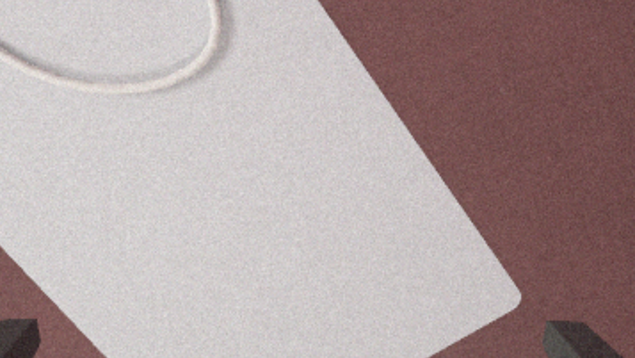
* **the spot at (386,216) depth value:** 29.2 cm
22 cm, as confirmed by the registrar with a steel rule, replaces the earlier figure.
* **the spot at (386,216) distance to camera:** 22 cm
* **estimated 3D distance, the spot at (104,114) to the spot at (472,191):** 14.7 cm
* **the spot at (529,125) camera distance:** 21 cm
